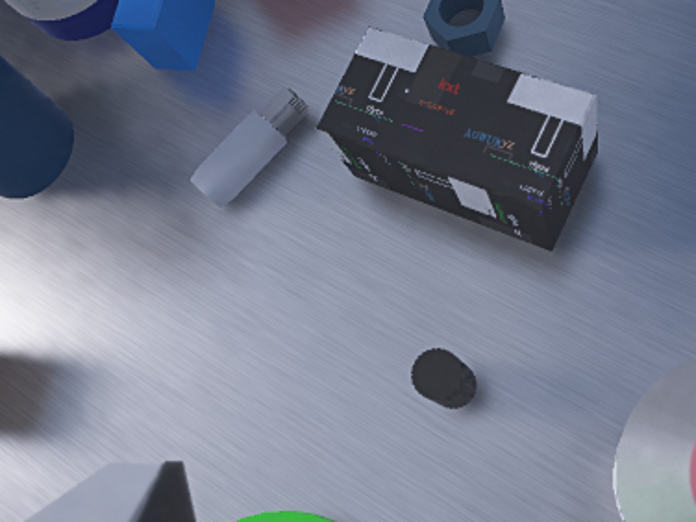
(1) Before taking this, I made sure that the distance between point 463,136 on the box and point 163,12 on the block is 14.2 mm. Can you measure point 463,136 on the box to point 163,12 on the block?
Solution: 14.2 mm can't be right. It looks like about 14.2 centimeters.
